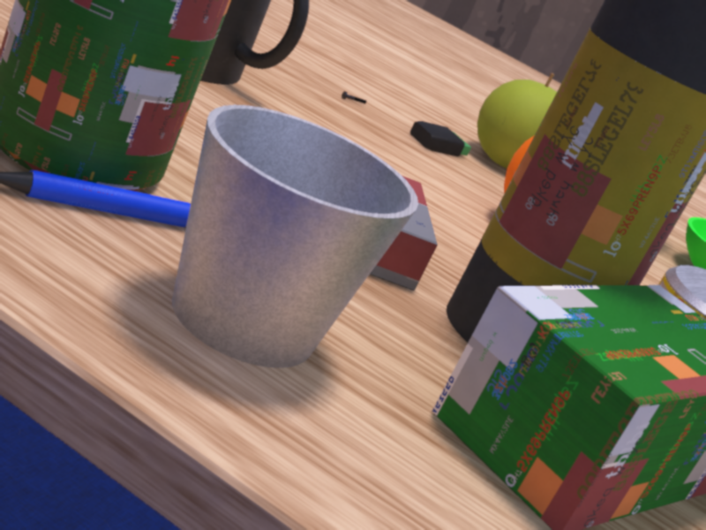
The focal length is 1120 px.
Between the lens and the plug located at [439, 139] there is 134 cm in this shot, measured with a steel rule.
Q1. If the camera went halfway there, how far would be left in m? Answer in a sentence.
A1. That comes to 0.67 meters.

